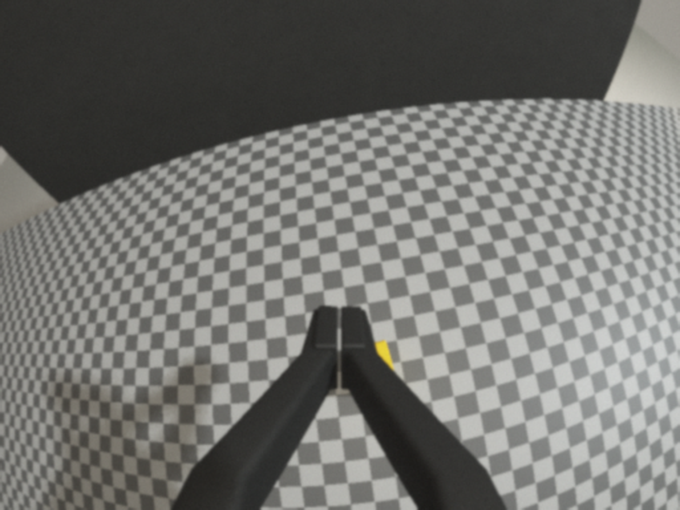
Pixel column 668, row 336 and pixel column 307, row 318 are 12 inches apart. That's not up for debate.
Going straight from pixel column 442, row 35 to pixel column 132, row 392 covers 26.8 inches.
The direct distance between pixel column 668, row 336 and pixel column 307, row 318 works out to 12 inches.
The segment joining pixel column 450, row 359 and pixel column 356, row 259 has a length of 3.9 inches.
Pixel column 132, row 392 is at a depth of 8.4 inches.
